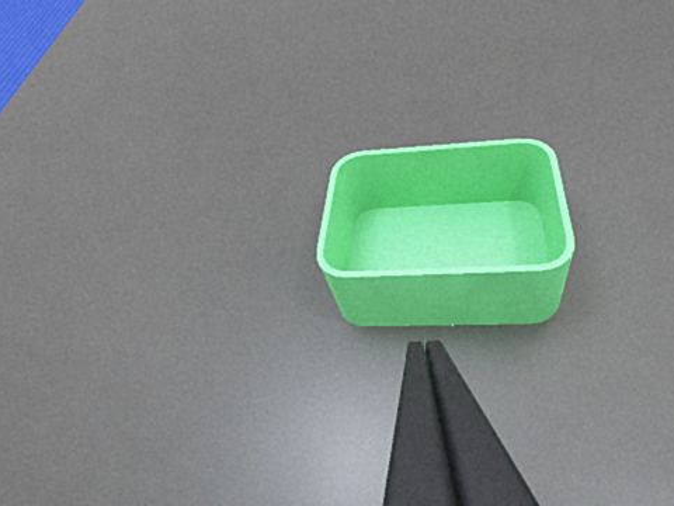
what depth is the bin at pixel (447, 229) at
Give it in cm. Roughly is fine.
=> ~32 cm
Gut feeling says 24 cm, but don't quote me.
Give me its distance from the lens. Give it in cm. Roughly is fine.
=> ~32 cm
